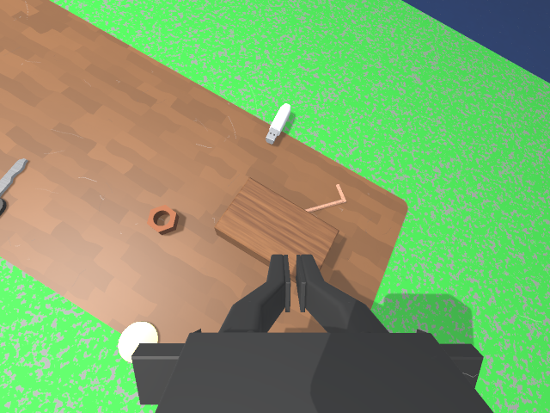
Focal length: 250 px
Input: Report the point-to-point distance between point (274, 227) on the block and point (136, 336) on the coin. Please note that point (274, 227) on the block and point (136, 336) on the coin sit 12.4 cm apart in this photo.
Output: 12.4 cm
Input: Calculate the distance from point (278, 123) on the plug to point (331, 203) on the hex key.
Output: about 9.1 cm
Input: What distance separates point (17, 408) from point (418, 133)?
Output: about 40.5 cm
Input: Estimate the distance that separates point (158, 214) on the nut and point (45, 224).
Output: about 8.5 cm
